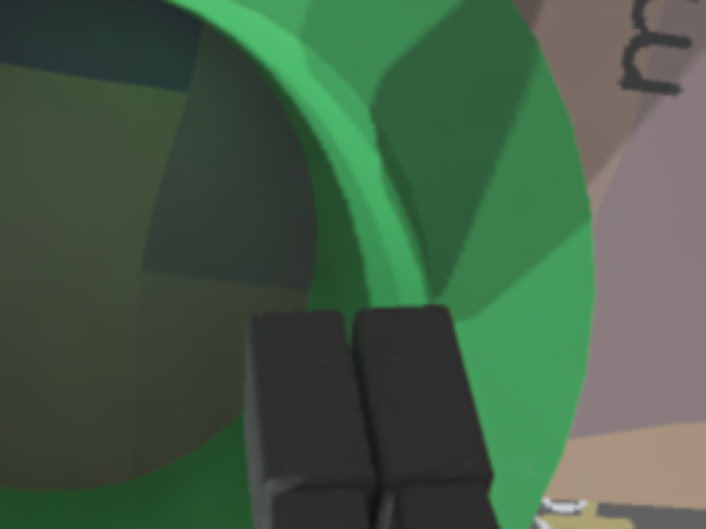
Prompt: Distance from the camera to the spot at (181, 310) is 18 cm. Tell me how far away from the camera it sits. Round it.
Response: 18 cm

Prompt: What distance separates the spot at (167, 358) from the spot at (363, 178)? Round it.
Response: roughly 5 cm

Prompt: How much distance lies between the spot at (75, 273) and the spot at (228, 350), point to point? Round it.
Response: roughly 3 cm

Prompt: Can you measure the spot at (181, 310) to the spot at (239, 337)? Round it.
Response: roughly 1 cm

